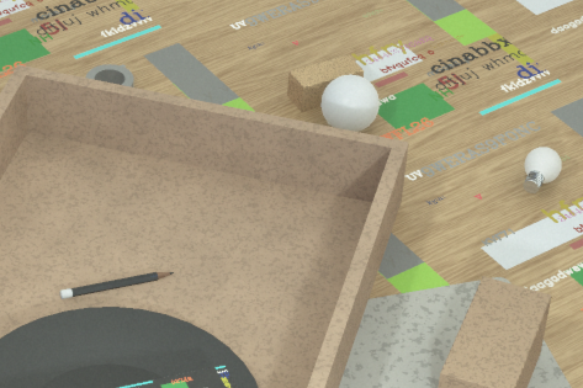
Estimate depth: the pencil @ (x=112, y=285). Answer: 1.95 metres
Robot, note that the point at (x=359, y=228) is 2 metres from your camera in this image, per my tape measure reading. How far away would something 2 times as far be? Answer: 4 metres
